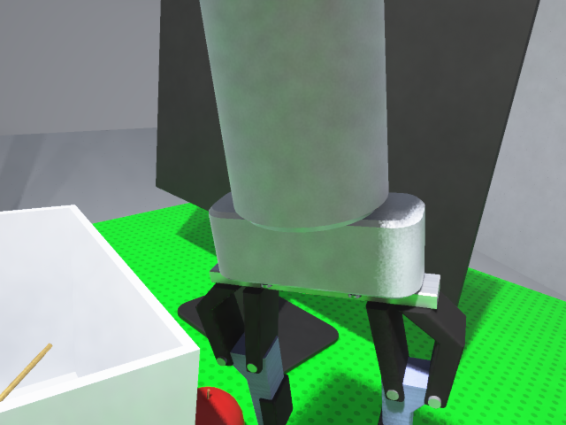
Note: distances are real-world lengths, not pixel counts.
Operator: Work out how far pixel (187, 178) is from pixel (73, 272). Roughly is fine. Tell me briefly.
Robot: 30 centimeters
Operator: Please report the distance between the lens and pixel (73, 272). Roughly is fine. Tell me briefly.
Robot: I'd say 52 centimeters.
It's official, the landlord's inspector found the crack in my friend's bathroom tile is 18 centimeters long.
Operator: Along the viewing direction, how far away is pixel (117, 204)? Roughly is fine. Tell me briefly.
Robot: It's 298 centimeters away.
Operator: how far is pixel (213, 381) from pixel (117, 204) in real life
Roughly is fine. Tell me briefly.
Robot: About 260 centimeters.
